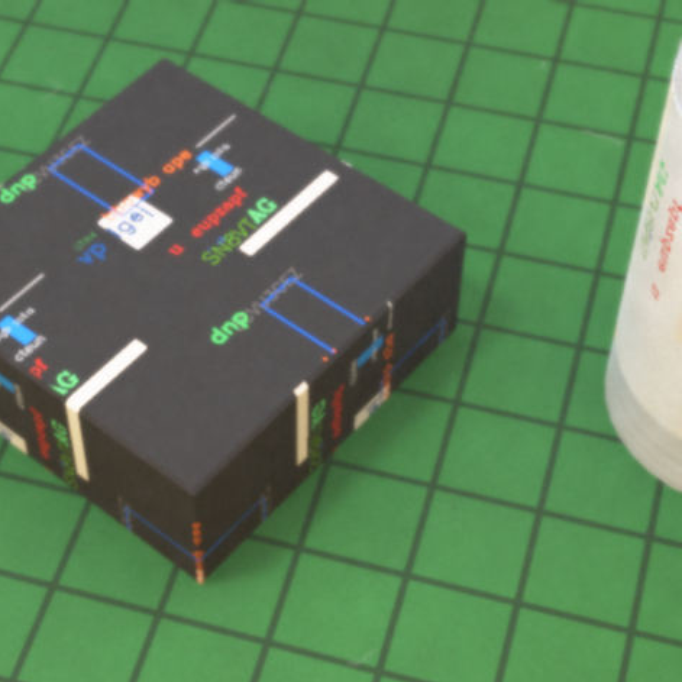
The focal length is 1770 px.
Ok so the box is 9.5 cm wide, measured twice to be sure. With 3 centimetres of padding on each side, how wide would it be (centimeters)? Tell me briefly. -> It works out to 15.5 centimetres.
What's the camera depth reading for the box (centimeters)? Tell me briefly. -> Depth: 37.2 centimetres.
